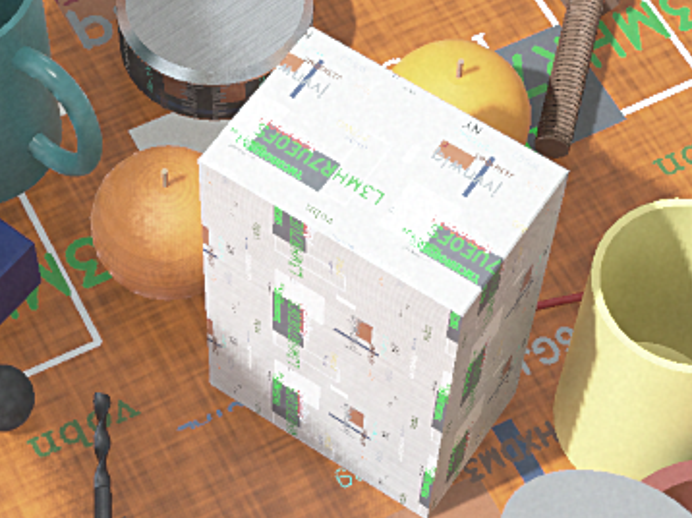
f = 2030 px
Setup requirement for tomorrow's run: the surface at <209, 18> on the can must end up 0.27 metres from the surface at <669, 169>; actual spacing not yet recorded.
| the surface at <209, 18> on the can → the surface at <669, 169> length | 0.21 metres. |
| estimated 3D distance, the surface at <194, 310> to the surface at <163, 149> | 0.07 metres. |
